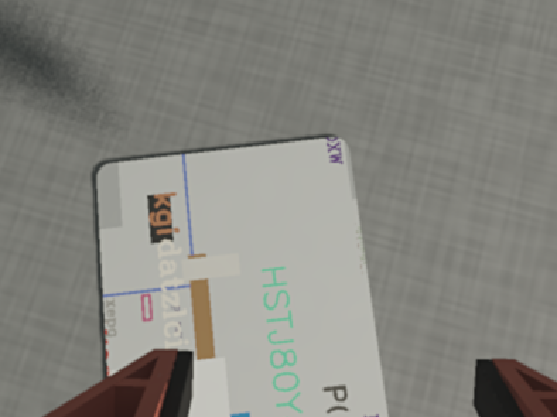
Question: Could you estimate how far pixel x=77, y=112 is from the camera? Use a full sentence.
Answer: The camera sees pixel x=77, y=112 at a depth of 201 mm.

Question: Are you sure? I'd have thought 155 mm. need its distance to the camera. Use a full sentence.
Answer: The camera sees pixel x=77, y=112 at a depth of 201 mm.

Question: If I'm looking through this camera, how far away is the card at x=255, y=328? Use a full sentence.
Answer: Measured from the camera, the card at x=255, y=328 is 189 mm away.

